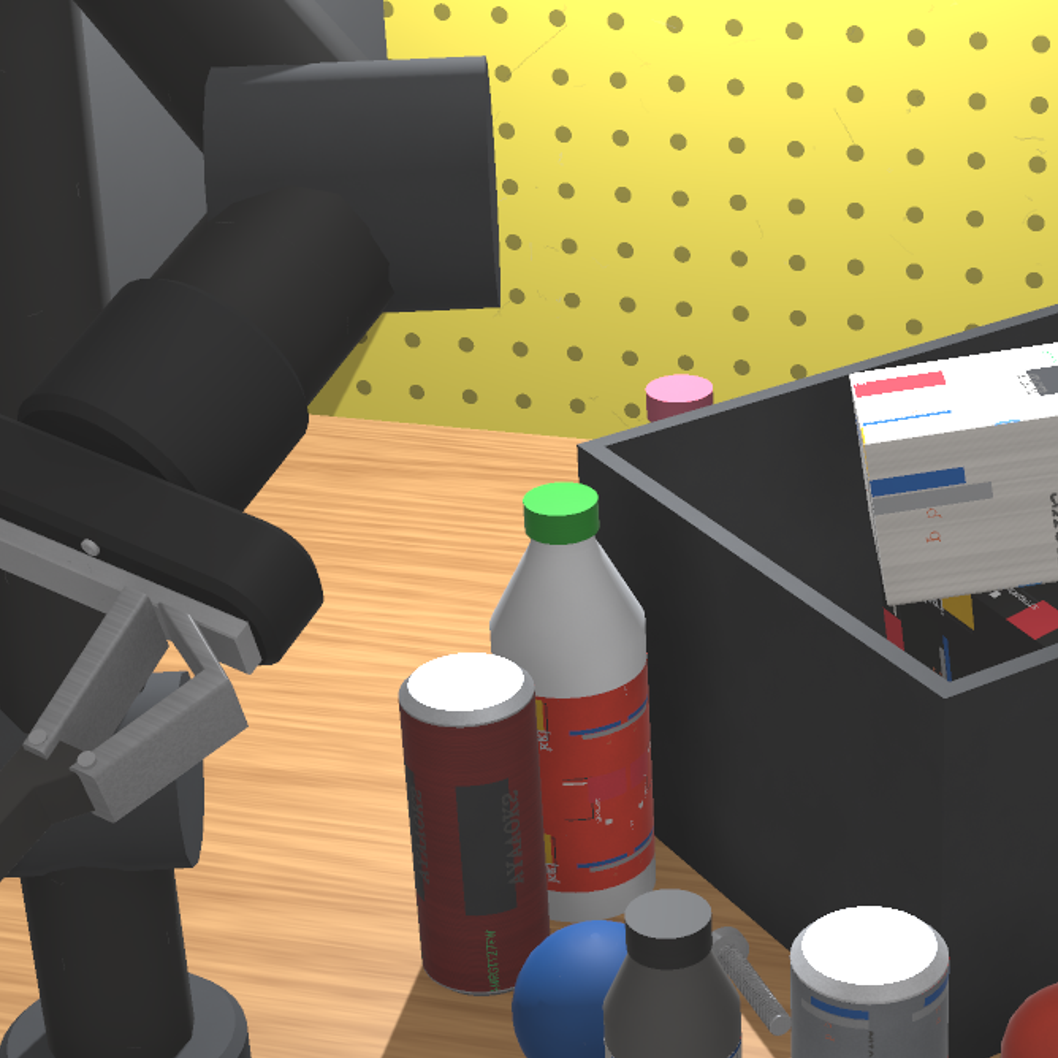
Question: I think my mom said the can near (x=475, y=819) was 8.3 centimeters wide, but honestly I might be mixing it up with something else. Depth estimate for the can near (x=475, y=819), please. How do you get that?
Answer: True size ≈ 5.2 cm
Opposite edges: (411, 829), (542, 819)
Apparent size = √((542 − 411)² + (829 − 819)²) = 131 px
Focal length ≈ 2920 px
Depth = focal length × true size / apparent size = 2920 × 5.2 / 131 = 115.9 cm
